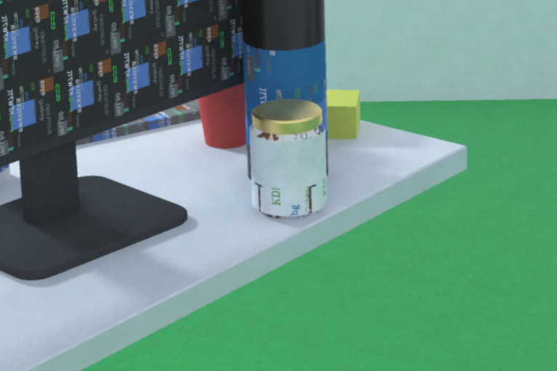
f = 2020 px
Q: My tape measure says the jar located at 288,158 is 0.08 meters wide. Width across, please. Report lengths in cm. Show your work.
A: True size: about 8.0 cm (from the question)
No estimate is needed, so the answer is 8.0 cm.
